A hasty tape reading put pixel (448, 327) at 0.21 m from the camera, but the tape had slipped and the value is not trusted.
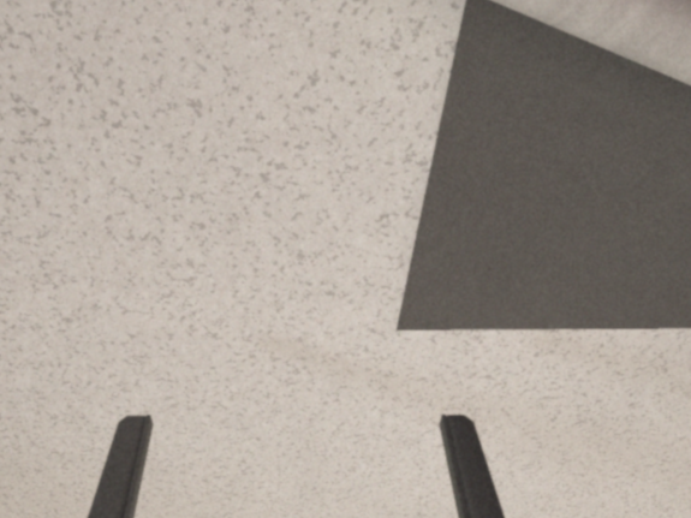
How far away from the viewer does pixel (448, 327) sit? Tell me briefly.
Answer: It's about 0.163 m away.
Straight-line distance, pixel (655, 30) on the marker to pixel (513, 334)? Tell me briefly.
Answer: About 0.093 m, straight-line.
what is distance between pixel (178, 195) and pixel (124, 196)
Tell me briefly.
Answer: Estimated: 0.012 m.
